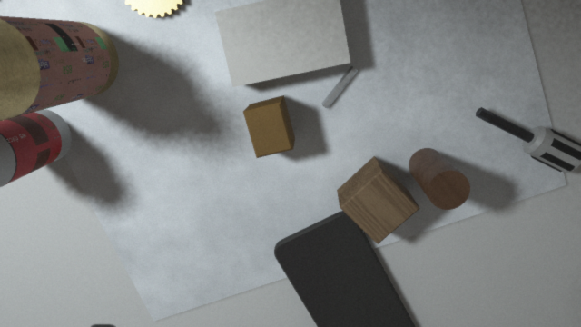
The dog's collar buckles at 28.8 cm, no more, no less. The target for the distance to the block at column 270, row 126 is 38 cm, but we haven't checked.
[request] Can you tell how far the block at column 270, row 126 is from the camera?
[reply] Estimated at 31.2 cm.
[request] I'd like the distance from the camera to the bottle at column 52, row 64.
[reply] It's about 25.6 cm away.
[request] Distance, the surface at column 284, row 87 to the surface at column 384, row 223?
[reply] Estimated: 12.8 cm.
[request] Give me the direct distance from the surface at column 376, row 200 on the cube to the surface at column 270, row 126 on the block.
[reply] About 9.3 cm apart.
